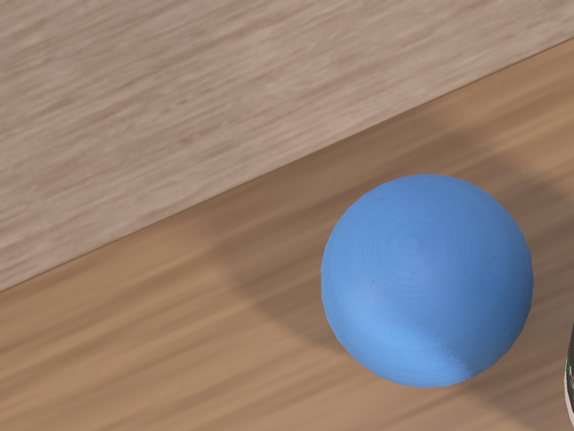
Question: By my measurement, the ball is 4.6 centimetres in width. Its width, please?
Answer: 4.6 centimetres

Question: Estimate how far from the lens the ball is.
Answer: 16.1 centimetres

